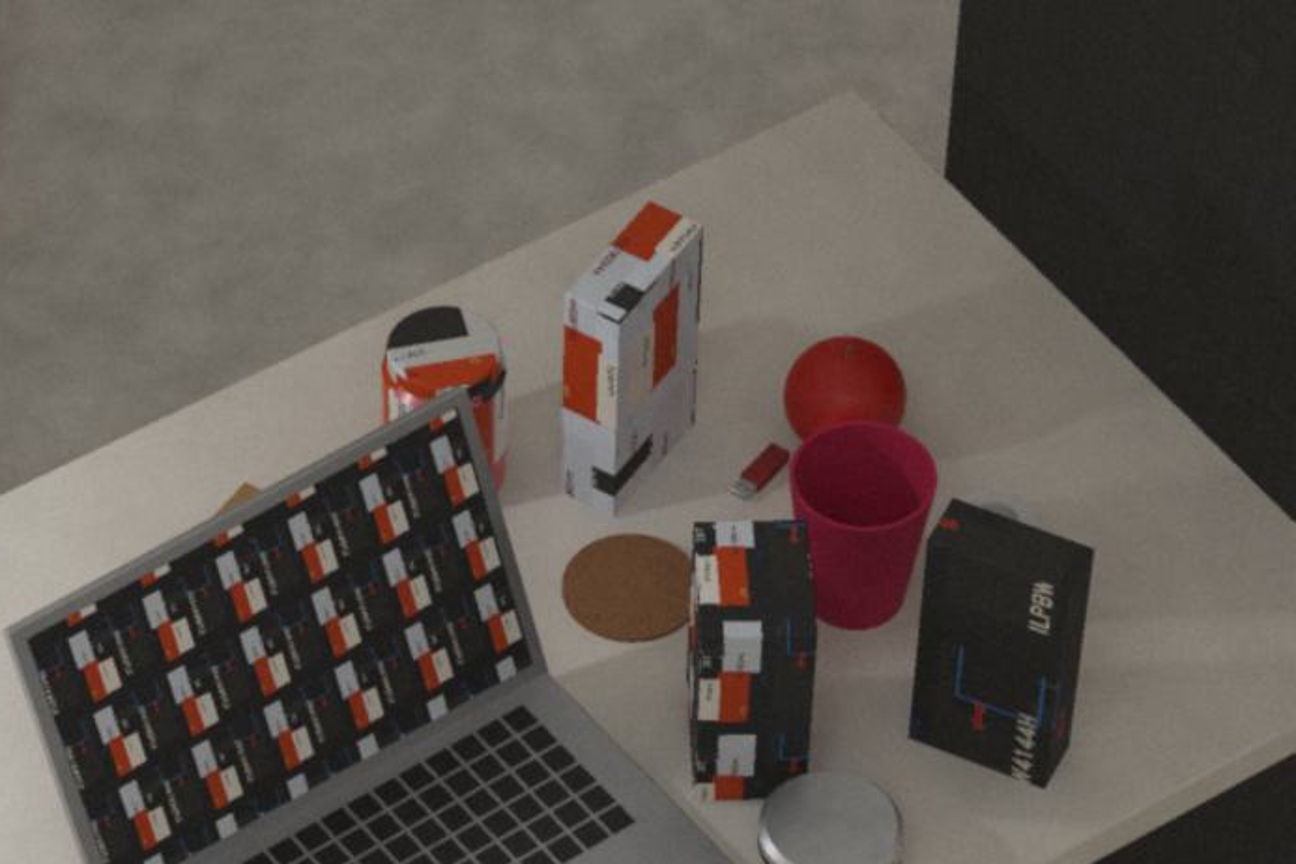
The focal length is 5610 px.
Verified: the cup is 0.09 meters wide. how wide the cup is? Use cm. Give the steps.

Real size = 9.0 cm, as given
No estimate is needed, so the answer is 9.0 cm.
